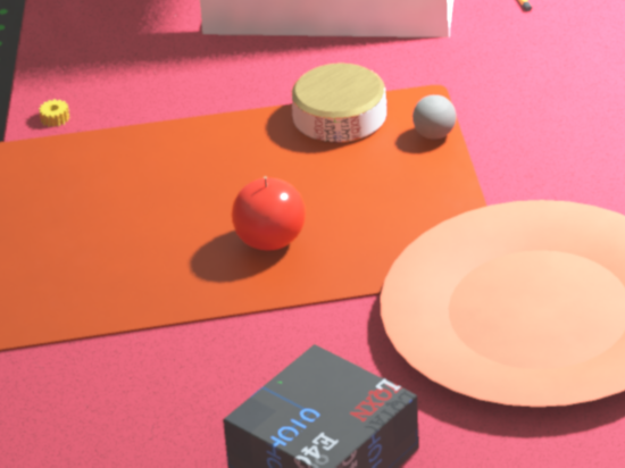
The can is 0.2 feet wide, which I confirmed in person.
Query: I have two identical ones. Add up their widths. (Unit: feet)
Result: 0.4 feet.
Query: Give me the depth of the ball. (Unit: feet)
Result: 5.2 feet.
